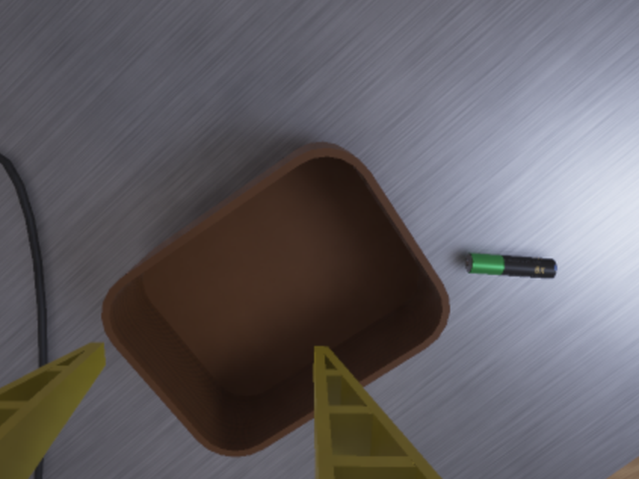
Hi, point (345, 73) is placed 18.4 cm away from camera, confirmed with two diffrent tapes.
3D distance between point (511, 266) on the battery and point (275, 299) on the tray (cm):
9.9
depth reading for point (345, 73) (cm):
18.4
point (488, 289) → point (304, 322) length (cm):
8.2
